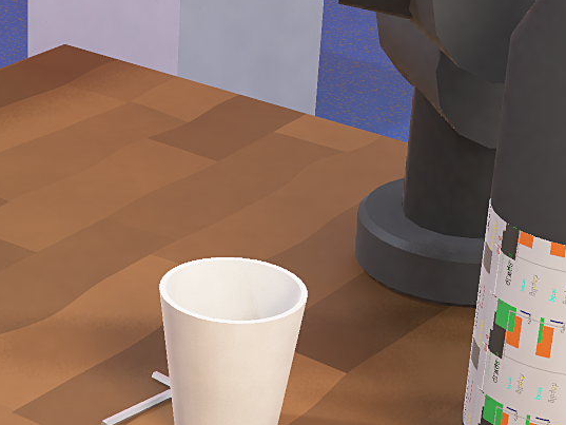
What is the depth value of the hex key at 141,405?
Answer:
about 94.3 cm
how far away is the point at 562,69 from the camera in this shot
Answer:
about 77.1 cm
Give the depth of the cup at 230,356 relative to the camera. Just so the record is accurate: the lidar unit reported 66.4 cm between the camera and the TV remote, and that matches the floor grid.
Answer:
about 87.6 cm
